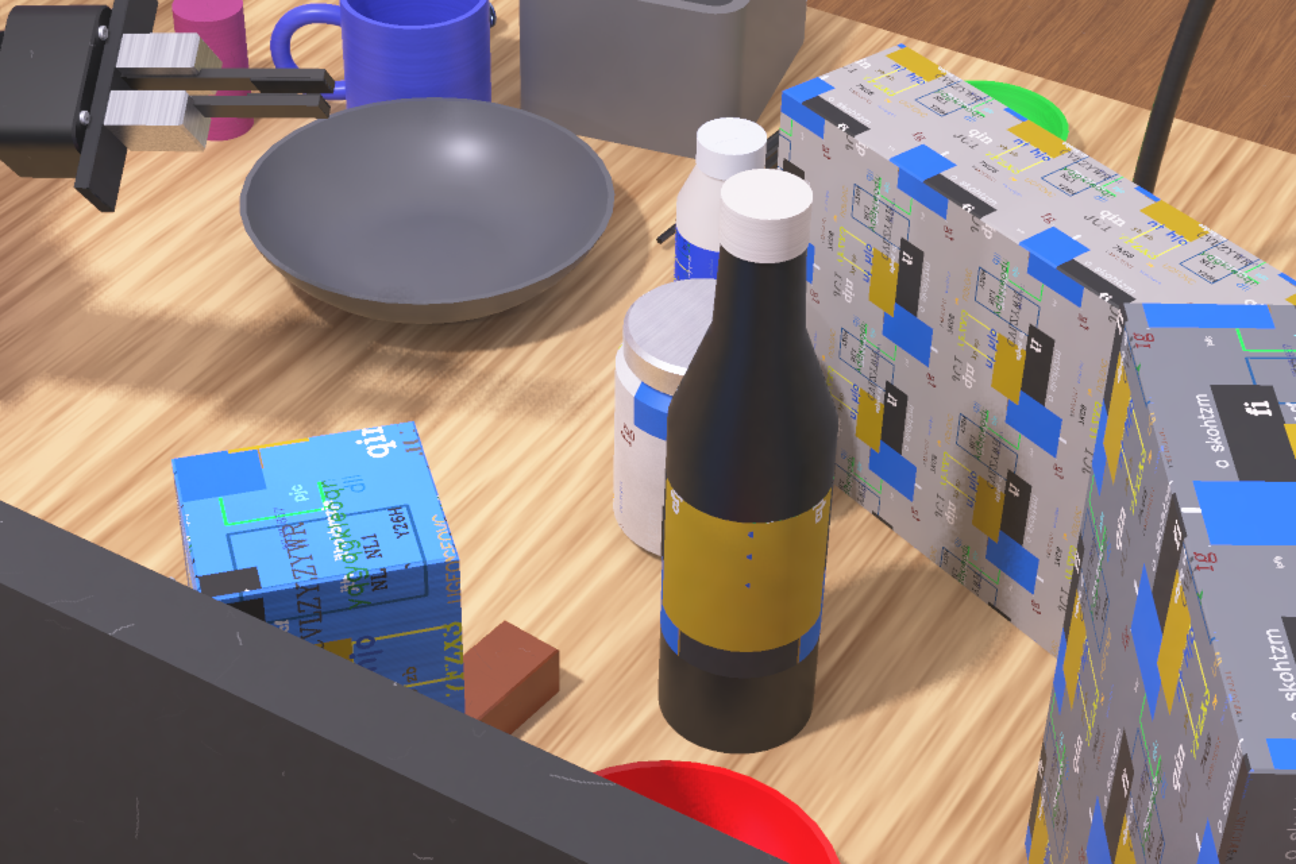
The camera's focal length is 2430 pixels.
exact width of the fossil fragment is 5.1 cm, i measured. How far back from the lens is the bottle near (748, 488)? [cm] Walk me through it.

Real span ≈ 5.9 cm
Edges: (665, 458), (834, 464)
Span in the image = √((834 − 665)² + (464 − 458)²) = 169 px
Depth = focal length × real span ÷ span in the image = 2430 × 5.9 ÷ 169 = 84.8 cm
